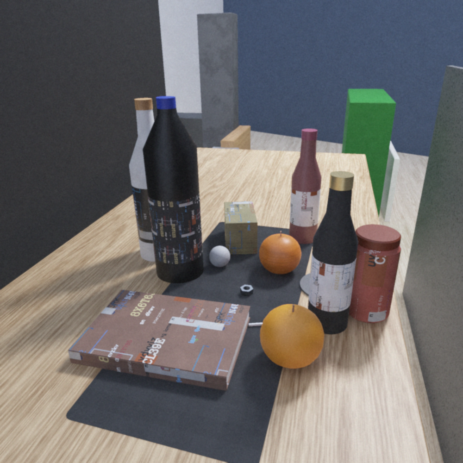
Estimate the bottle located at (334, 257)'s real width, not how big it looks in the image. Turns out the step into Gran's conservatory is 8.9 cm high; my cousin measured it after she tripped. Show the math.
Distance: about 53.7 cm
Endpoints: (312, 250), (356, 254)
Span in the image = sqrt((356 - 312)^2 + (254 - 250)^2) = 44 px
Focal length: about 400 px
Actual span = distance * span in the image / focal length = 53.7 * 44 / 400 = 5.9 cm
